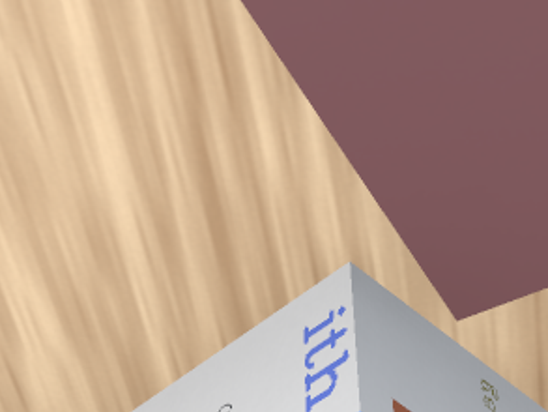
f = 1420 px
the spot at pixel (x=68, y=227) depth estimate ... 16 cm
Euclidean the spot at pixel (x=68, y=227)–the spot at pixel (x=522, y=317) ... 5.5 cm
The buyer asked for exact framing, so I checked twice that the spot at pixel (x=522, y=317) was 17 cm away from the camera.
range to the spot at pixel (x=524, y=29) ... 13.7 cm
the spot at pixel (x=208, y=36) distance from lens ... 14.3 cm
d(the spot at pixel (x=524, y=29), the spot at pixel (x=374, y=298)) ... 3.9 cm
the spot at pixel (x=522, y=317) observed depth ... 17 cm
